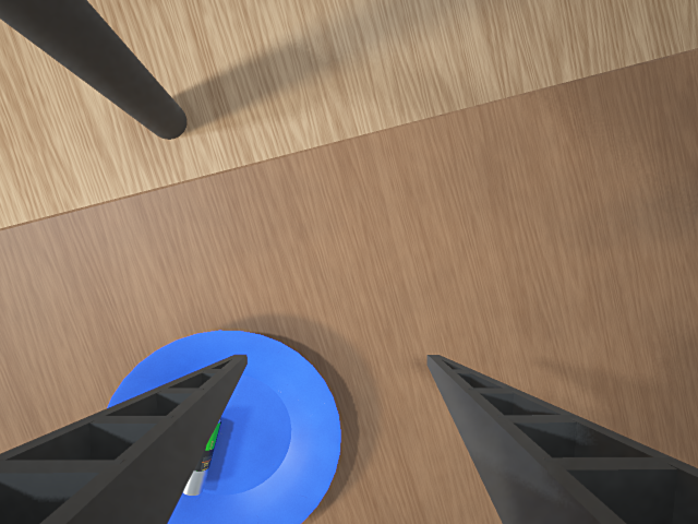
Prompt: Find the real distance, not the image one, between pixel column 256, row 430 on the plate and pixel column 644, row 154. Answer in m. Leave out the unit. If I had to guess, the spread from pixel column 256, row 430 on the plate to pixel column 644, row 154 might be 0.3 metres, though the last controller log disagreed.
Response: 0.371

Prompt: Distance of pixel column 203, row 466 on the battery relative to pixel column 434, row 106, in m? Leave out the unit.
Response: 0.992

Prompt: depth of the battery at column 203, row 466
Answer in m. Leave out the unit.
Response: 0.251

